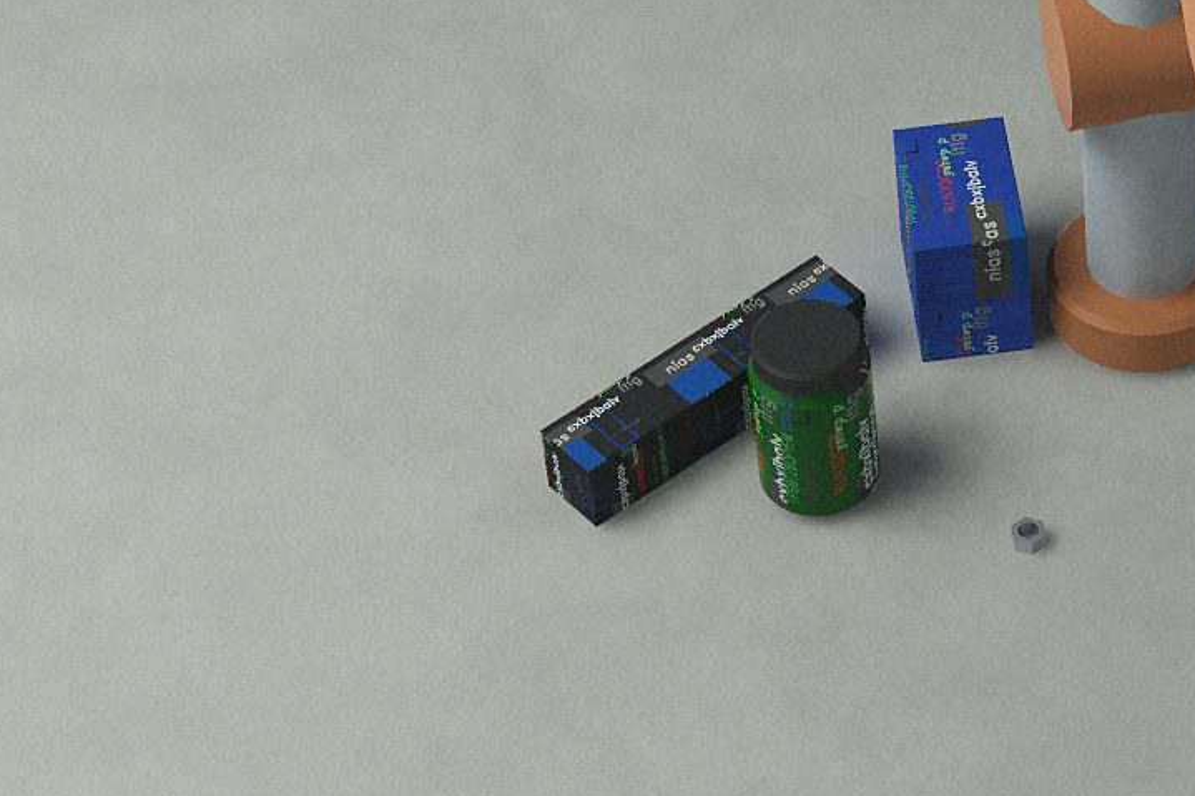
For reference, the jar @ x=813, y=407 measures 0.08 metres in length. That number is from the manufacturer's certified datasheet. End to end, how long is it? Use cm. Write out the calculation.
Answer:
True span ≈ 8.0 cm (your figure)
No estimate is needed, so the answer is 8.0 cm.
